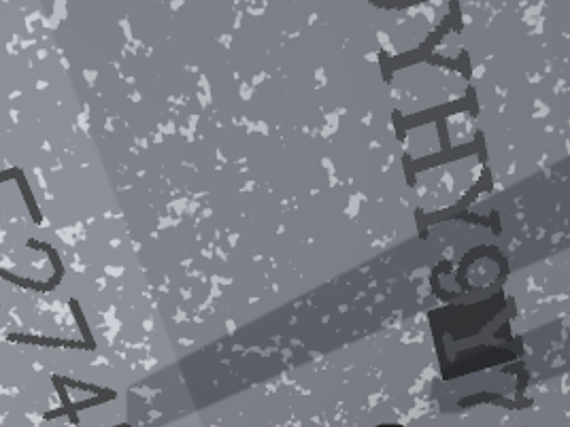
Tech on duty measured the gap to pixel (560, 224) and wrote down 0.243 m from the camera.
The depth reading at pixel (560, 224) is 0.243 m.
